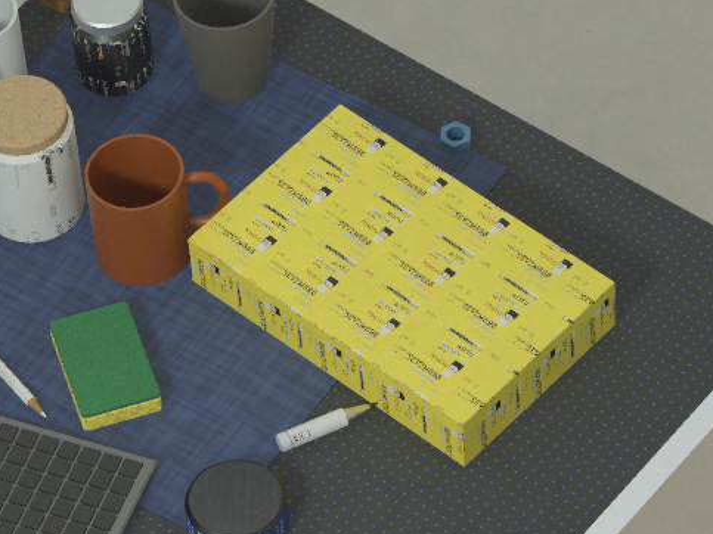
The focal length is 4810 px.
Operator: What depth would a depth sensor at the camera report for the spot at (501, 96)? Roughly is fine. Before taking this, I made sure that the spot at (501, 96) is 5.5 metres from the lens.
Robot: According to the information above, 5.5 metres.
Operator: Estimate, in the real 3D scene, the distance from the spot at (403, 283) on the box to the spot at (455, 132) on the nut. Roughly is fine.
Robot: It comes to 0.2 metres.
